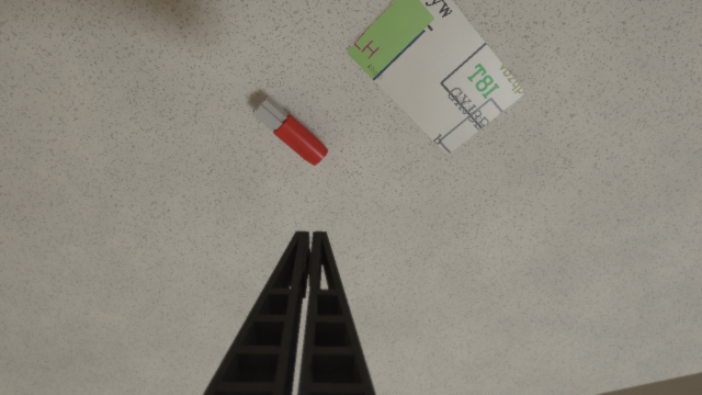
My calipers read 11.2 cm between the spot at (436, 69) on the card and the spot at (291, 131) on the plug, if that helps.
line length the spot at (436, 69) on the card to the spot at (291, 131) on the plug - 11.2 cm.
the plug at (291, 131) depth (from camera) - 30.4 cm.
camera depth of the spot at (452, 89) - 30.3 cm.
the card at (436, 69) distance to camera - 29.5 cm.
